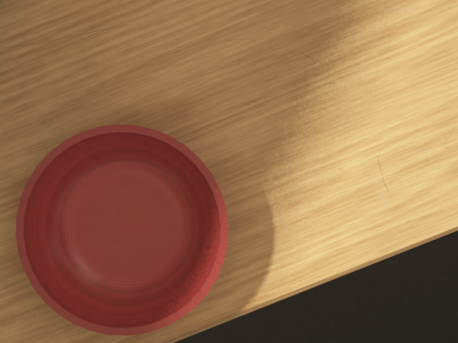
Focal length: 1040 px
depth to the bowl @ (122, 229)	422 millimetres
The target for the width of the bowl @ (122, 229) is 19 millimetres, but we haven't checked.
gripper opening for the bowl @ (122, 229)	83 millimetres
